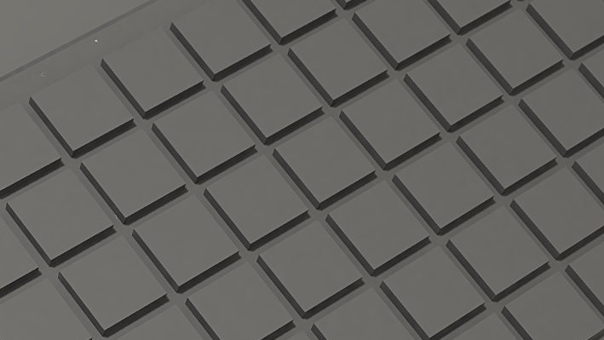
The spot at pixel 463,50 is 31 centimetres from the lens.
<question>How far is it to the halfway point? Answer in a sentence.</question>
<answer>It works out to 15.5 centimetres.</answer>
